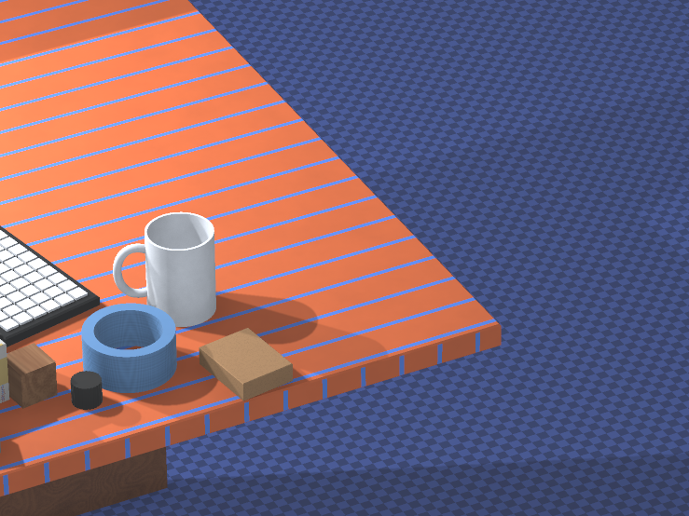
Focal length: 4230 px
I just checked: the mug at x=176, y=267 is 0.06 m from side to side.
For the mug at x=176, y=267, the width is 0.06 m.
